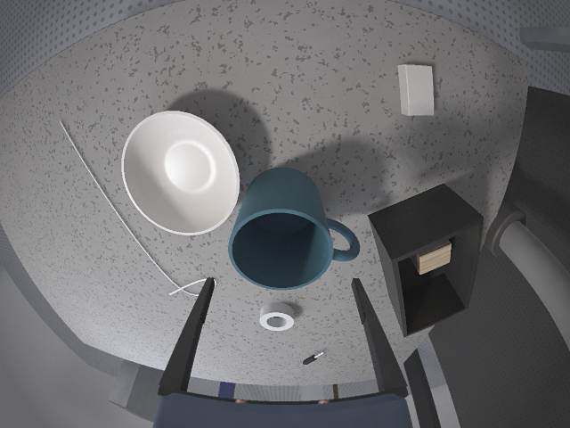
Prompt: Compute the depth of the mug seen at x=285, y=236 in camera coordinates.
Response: 26.3 cm

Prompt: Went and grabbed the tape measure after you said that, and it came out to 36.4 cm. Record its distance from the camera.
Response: 36.4 cm

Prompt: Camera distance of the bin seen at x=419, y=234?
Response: 27.3 cm

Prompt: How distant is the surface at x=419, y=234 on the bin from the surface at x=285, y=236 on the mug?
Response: 19.8 cm

